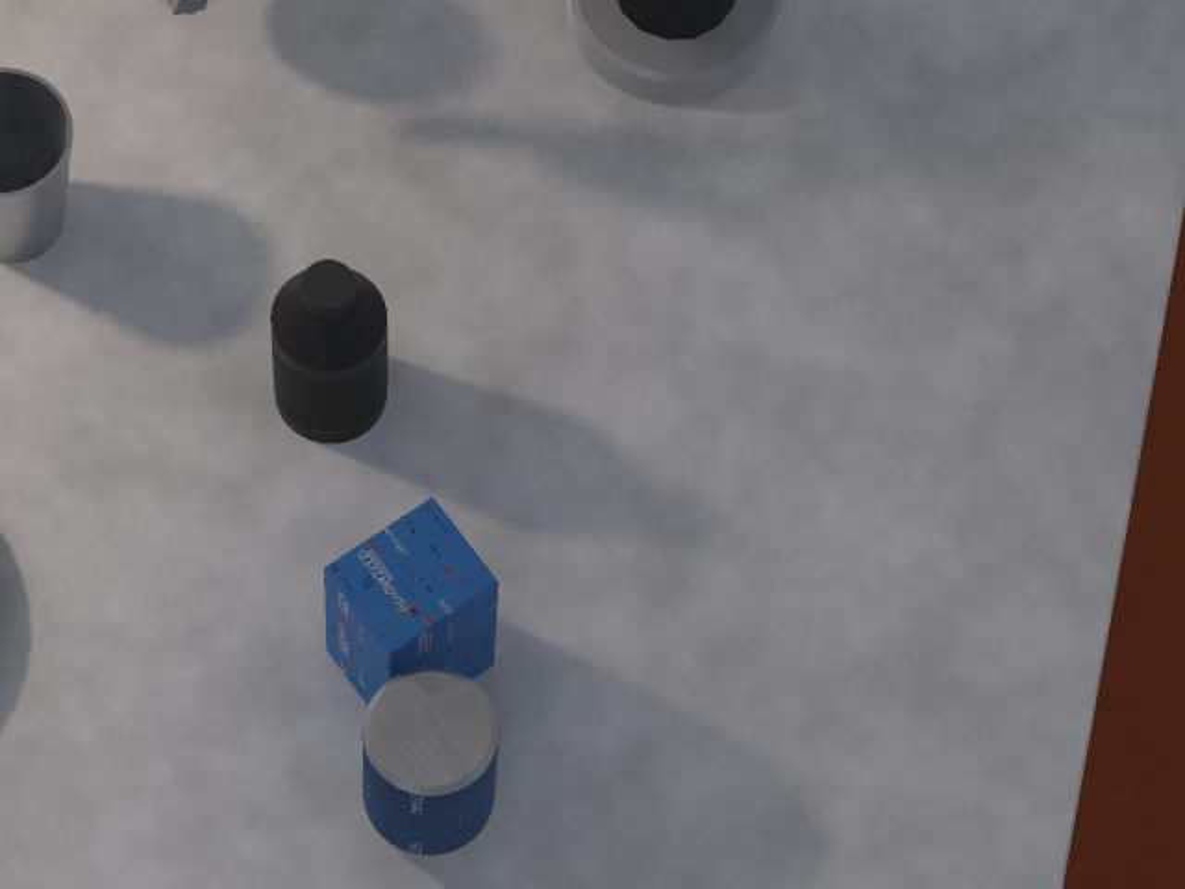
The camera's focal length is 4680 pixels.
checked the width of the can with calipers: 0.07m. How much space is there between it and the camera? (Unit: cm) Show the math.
Actual size = 7.0 cm (given)
Edges: (363, 761), (497, 761)
Size in the image = 497 - 363 = 134 px
Depth = focal length · actual size / size in the image = 4680 · 7.0 / 134 = 244.5 cm
